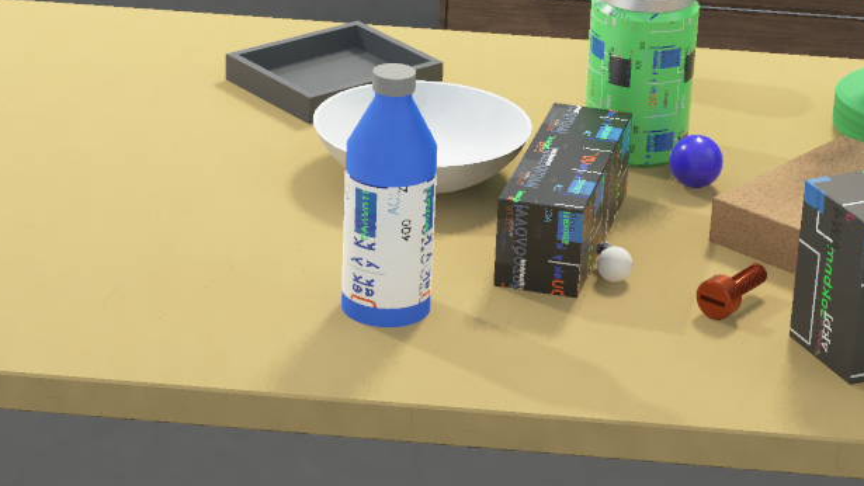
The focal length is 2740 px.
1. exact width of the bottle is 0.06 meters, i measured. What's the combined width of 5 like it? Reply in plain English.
That would be 0.3 meters.
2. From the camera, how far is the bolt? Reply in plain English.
The distance from the camera to the bolt is 1.87 meters.
